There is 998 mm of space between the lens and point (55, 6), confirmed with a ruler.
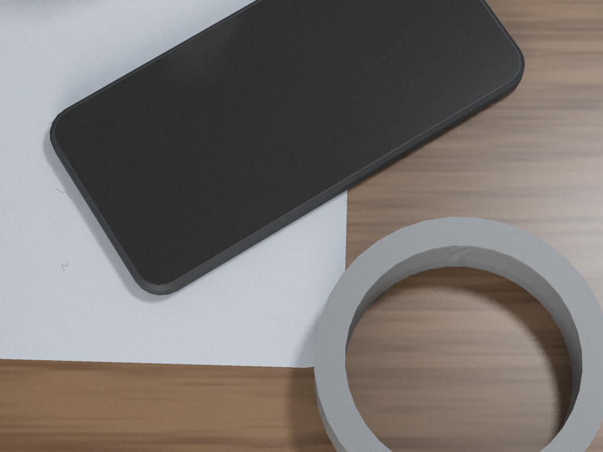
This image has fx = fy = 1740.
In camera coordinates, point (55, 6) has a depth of 998 mm.
